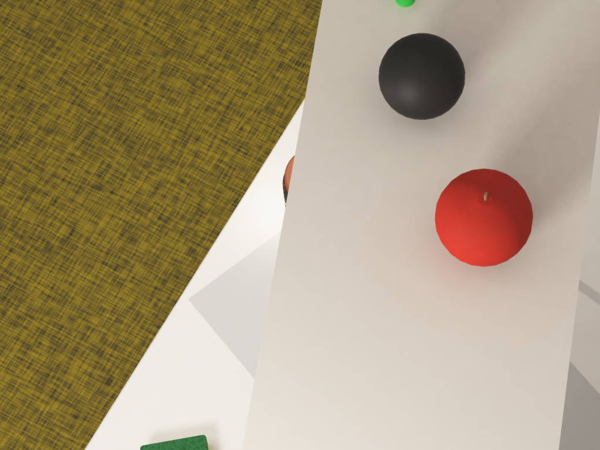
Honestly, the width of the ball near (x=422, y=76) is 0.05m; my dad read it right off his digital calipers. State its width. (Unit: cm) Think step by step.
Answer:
True span ≈ 5.0 cm (as stated)
No estimate is needed, so the answer is 5.0 cm.
